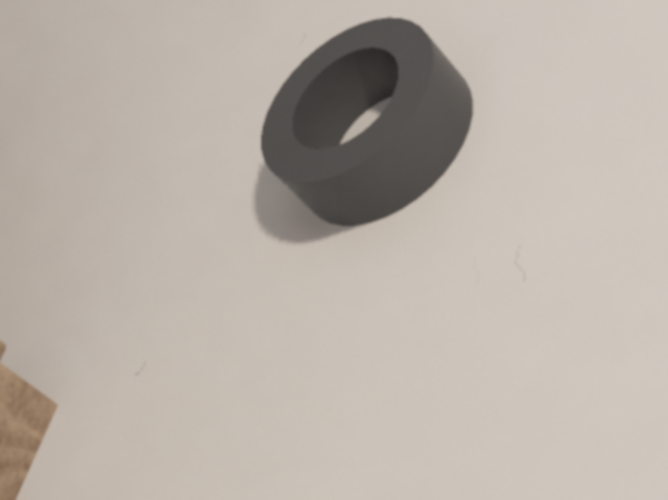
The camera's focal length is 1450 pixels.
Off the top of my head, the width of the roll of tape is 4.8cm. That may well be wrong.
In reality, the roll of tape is 5cm wide.
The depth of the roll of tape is 34.1cm.
